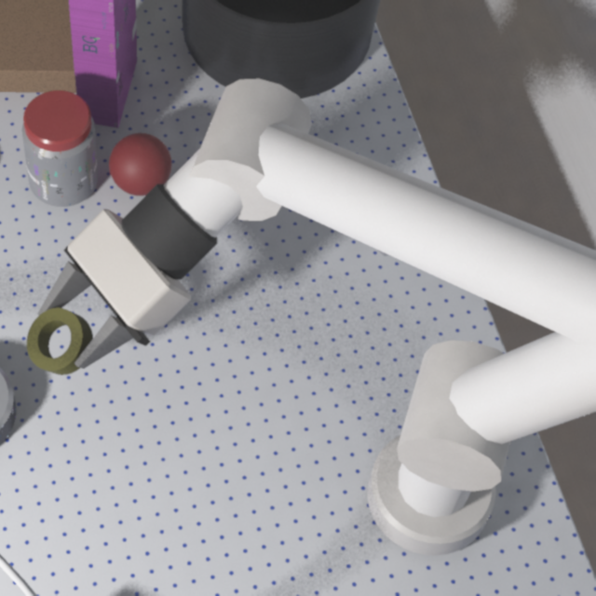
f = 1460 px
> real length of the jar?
0.11 metres
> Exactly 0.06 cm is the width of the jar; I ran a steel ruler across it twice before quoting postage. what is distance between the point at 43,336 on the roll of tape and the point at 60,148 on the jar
0.18 metres
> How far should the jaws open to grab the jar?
0.06 cm can't be right. It looks like about 0.06 metres.
